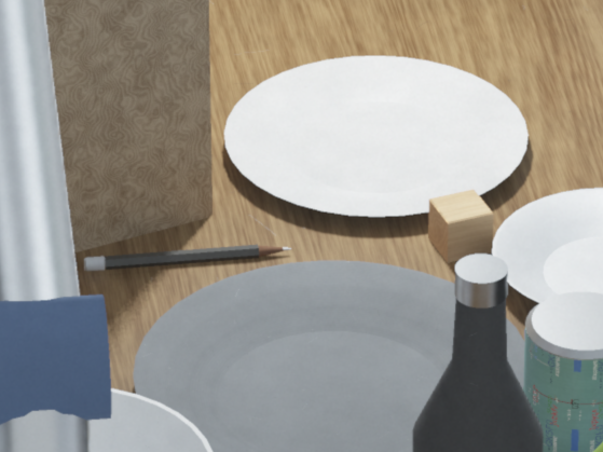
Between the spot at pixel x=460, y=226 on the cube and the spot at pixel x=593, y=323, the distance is 26 cm.
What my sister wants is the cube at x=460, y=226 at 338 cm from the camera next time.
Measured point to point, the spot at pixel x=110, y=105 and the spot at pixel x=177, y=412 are 30 cm apart.
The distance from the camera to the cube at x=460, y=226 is 314 cm.
